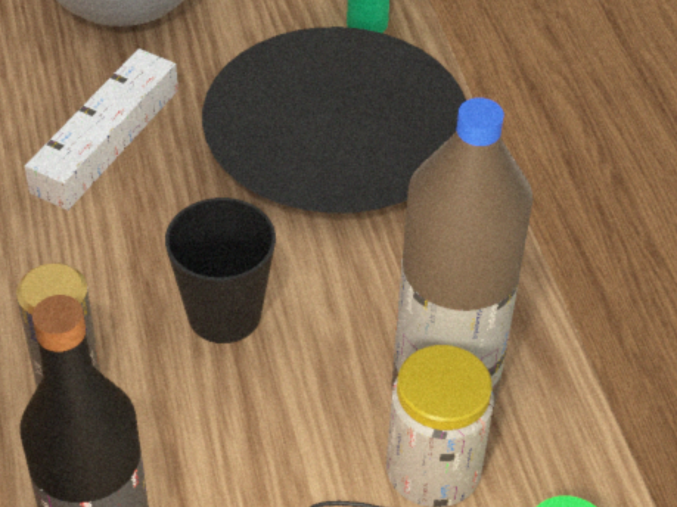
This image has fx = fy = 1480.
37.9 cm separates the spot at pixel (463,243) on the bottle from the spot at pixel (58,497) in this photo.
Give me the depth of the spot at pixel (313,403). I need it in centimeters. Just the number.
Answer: 142.8
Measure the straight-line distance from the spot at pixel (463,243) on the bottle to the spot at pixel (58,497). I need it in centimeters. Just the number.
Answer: 37.9
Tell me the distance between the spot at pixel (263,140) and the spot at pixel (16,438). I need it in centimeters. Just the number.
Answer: 45.3
